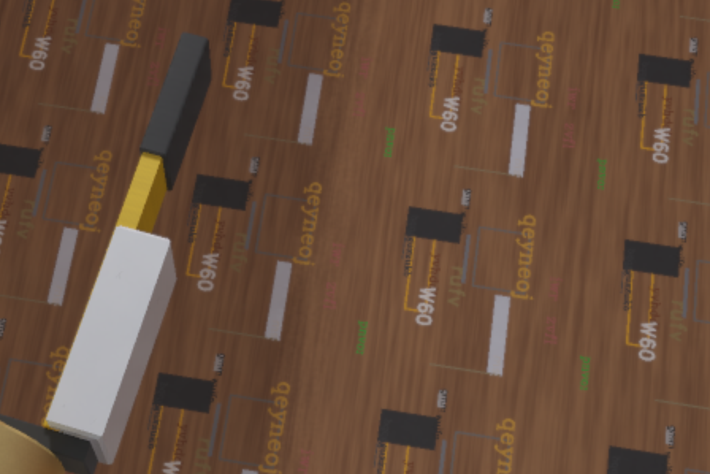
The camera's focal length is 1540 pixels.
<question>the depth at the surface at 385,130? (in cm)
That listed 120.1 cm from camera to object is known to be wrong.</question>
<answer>161</answer>
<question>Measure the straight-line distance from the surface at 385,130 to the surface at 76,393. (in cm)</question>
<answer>122.3</answer>
